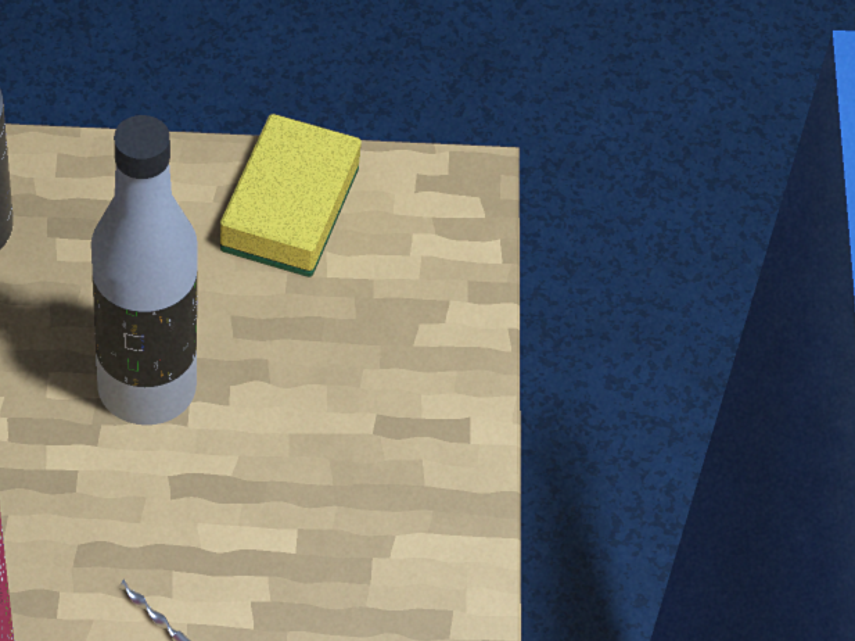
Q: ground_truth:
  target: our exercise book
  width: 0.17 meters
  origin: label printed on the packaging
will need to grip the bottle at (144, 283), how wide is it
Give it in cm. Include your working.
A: Depth ≈ 152.2 cm
Edge pixels: (92, 270), (197, 270)
Size in the image = 197 - 92 = 105 px
Focal length ≈ 2720 px
Actual size = depth · size in the image / focal length = 152.2 · 105 / 2720 = 5.9 cm
